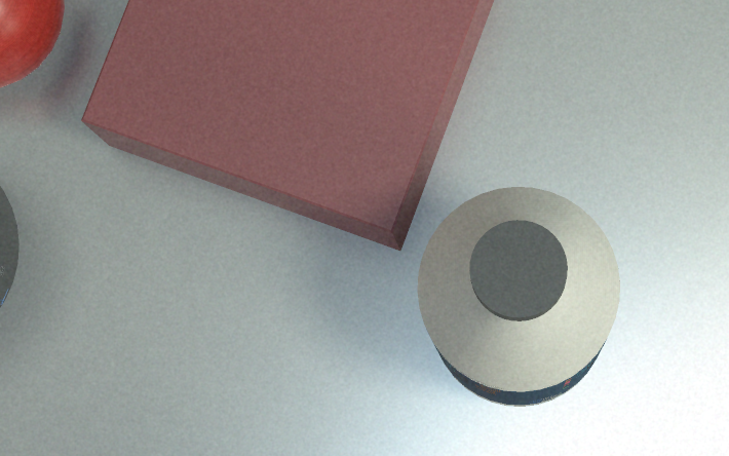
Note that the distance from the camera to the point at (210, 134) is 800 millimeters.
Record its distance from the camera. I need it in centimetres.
80 cm
